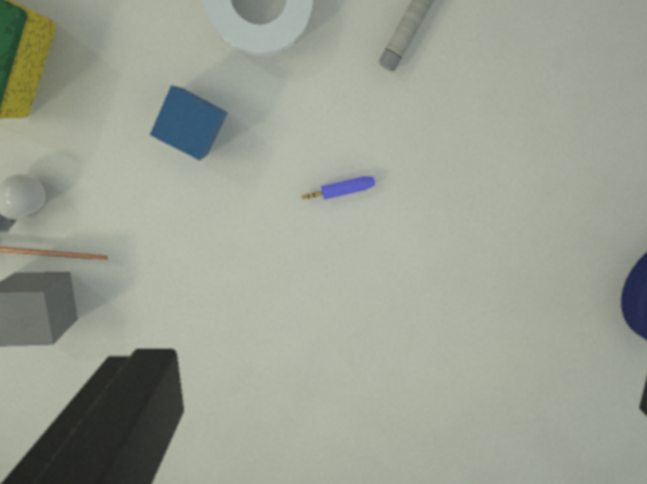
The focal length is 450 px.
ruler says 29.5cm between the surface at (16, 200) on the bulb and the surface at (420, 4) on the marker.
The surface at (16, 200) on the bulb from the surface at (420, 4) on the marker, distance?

29.5cm.

